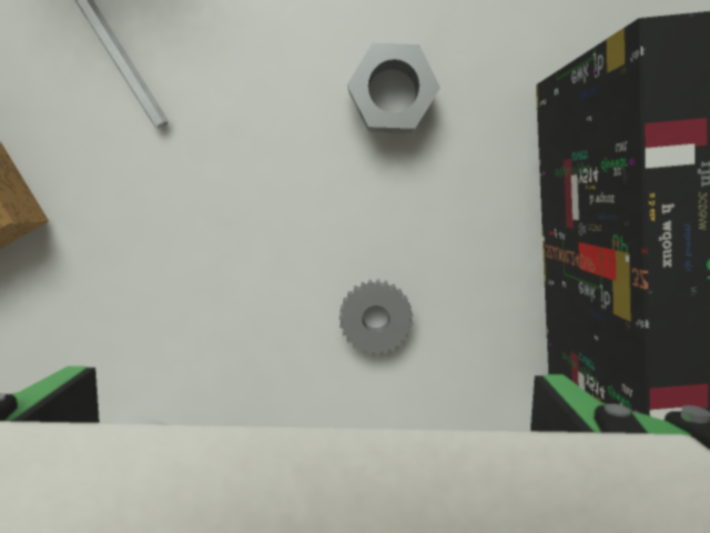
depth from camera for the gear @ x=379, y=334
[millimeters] 231 millimetres
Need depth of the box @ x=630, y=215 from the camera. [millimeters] 154 millimetres
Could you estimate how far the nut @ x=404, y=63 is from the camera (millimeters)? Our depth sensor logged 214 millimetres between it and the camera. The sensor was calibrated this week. 214 millimetres
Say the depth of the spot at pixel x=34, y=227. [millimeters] 235 millimetres
